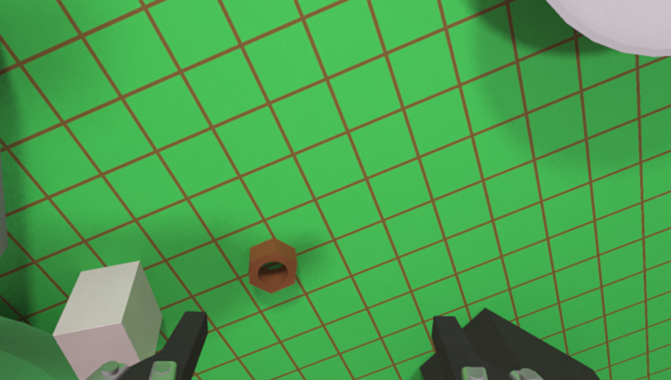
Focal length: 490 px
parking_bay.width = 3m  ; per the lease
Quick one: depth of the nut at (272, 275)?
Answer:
The camera is 0.279m from the nut at (272, 275).
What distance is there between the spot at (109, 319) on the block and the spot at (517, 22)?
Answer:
roughly 0.239m
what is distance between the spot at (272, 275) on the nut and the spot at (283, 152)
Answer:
The distance is about 0.076m.
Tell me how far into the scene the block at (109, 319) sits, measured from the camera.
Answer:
Depth: 0.229m.
